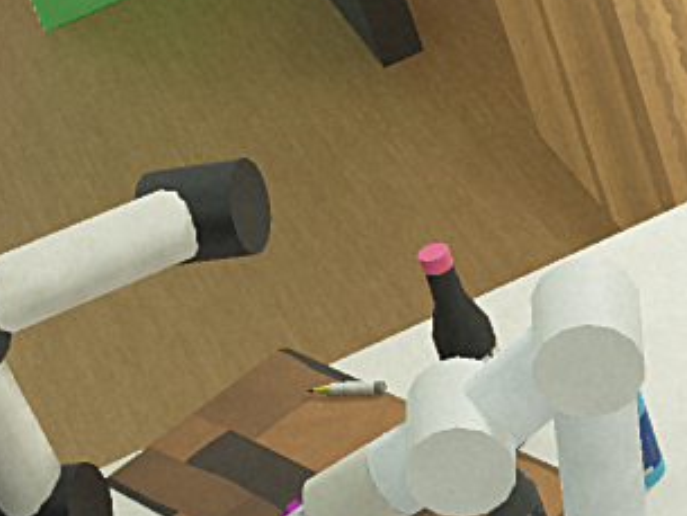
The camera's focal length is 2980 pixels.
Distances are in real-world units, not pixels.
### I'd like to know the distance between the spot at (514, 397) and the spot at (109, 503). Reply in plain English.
approx 0.7m

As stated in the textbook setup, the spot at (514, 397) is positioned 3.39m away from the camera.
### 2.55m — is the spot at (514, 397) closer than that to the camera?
nope

